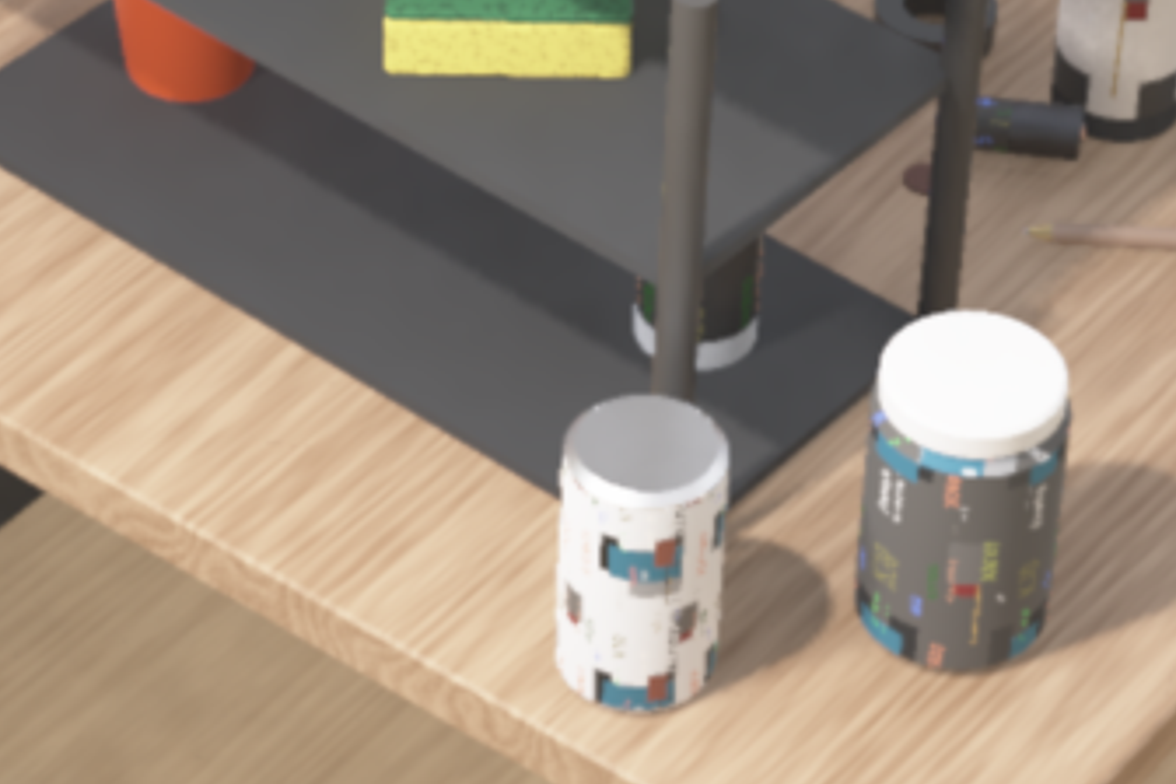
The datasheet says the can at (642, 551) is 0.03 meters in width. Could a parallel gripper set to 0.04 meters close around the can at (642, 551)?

yes

